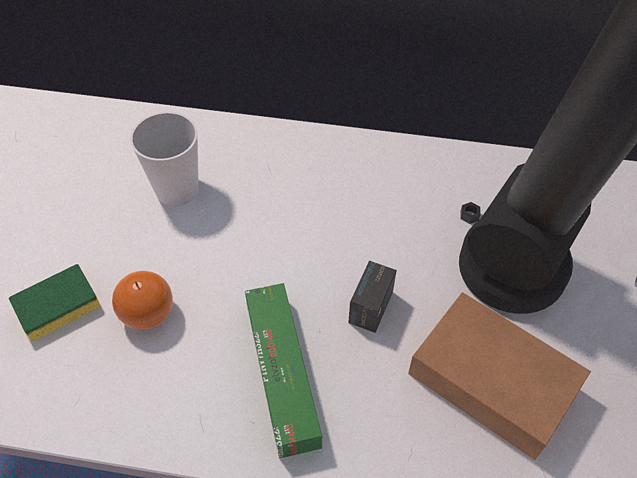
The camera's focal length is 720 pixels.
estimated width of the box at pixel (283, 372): 2 in
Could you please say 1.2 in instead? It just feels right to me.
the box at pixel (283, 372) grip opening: 2 in
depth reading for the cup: 39.9 in
